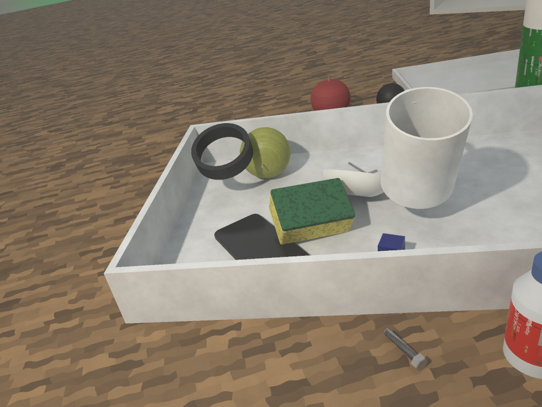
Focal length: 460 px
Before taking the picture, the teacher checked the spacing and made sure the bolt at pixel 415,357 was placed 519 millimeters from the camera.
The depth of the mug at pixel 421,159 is 627 millimeters.
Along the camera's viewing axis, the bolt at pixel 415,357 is 519 millimeters out.
